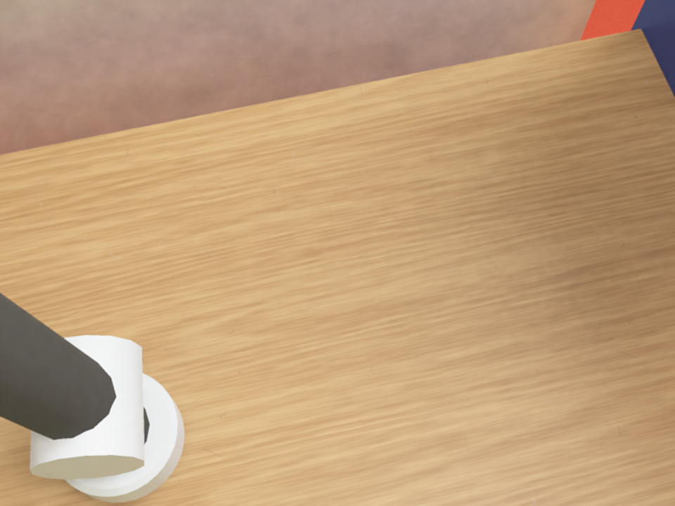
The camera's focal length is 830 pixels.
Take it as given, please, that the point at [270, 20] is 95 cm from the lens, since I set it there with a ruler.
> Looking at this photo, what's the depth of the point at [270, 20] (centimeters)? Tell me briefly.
That's 95 cm.
